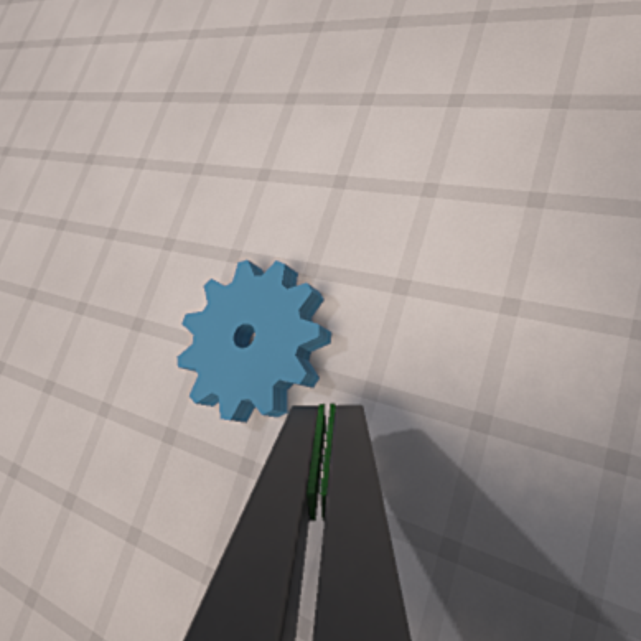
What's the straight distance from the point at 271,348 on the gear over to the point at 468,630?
~8.3 cm.
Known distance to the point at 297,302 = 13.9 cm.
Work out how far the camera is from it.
13.9 cm.
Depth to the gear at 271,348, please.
~13.9 cm.
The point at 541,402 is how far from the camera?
~11.1 cm.
